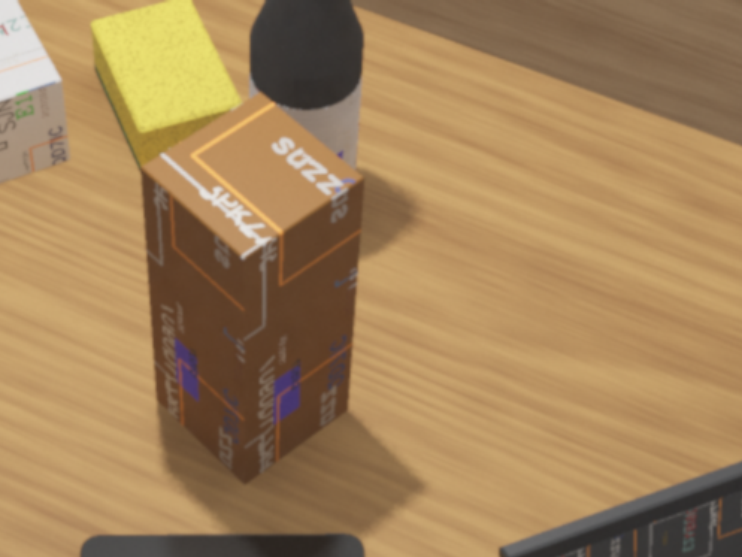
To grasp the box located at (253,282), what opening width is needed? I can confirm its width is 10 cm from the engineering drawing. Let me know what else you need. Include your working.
True span ≈ 10.0 cm (from the question)
Answer: 10.0 cm
